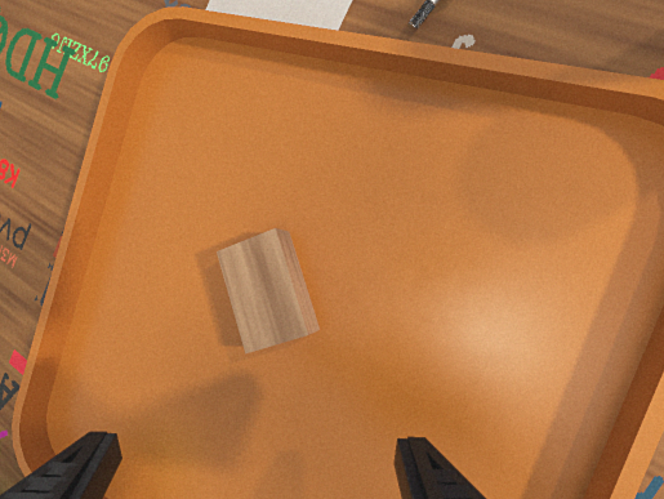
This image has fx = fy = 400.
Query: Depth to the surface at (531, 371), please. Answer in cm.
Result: ~12.6 cm
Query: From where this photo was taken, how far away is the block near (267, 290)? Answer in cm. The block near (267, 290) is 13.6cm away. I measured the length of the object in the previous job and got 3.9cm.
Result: 13.6 cm
